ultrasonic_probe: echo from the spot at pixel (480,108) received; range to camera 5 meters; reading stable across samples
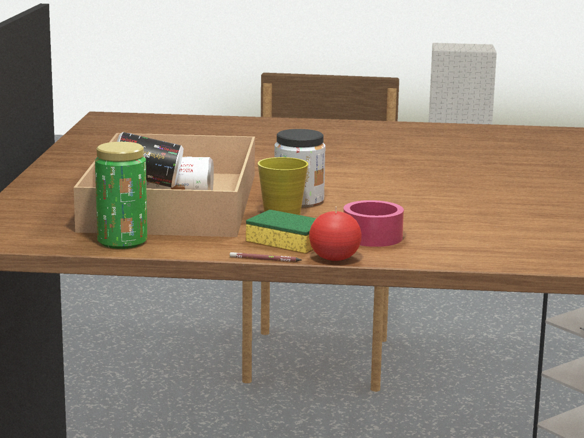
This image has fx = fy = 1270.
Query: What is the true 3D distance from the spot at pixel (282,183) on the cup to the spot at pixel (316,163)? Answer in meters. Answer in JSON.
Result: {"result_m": 0.12}
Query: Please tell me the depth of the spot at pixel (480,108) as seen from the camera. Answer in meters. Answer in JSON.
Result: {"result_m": 5}
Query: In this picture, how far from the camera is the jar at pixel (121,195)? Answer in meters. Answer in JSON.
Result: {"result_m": 1.94}
